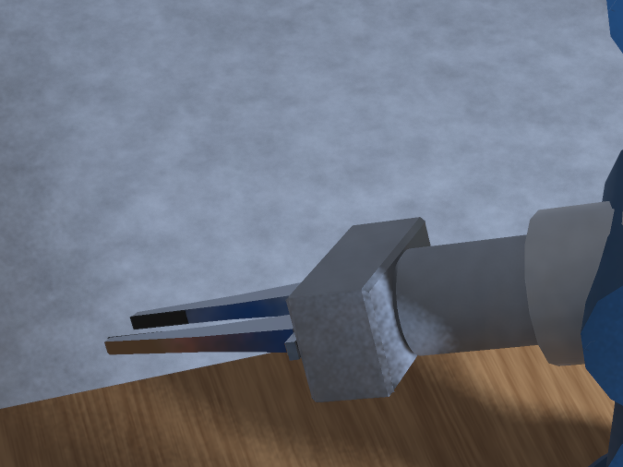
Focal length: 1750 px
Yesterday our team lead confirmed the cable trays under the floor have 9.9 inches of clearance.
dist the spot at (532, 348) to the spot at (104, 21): 73.8 inches
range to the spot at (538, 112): 104.1 inches
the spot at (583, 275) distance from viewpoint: 30.2 inches
